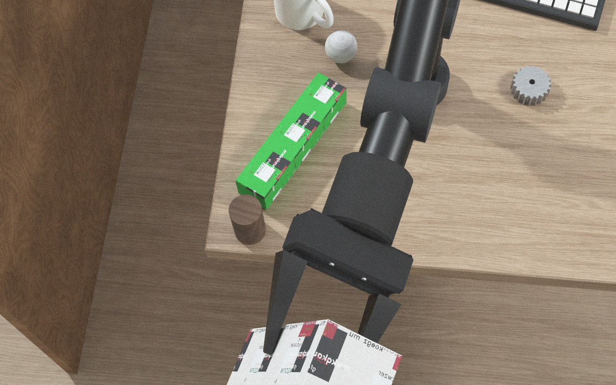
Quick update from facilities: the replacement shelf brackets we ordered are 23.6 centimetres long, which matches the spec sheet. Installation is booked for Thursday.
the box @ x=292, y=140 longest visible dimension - 18.6 centimetres
